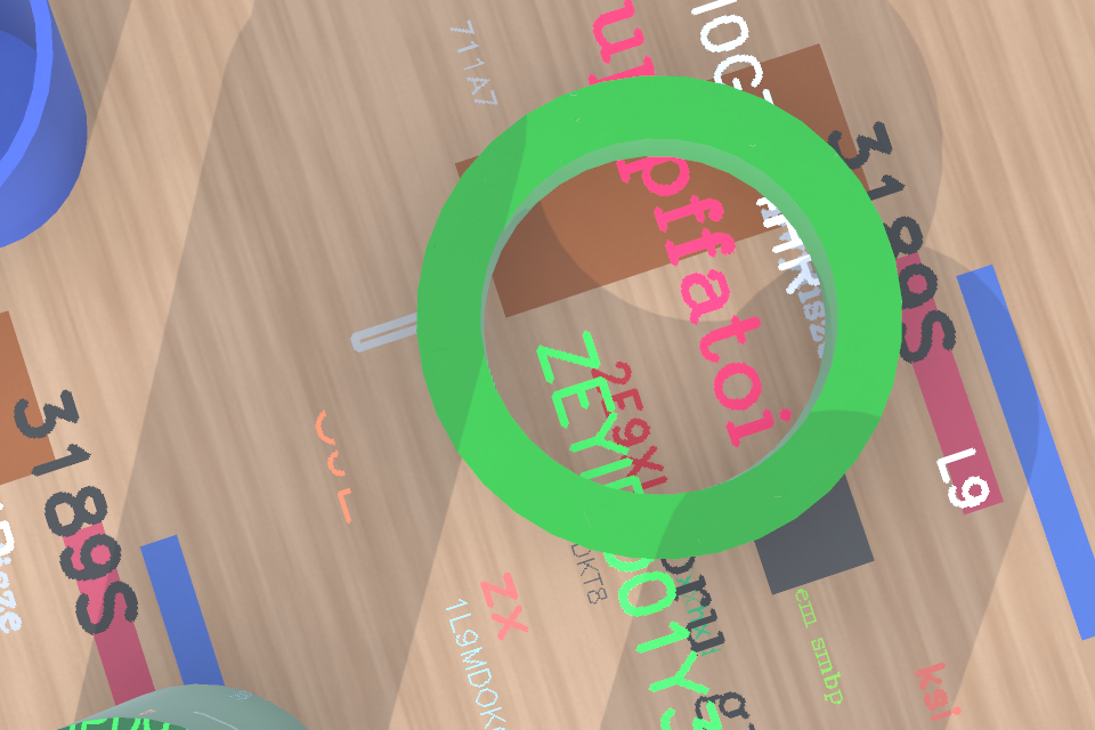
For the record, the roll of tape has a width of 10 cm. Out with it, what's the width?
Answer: 10 cm
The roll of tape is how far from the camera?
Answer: approx. 48.8 cm
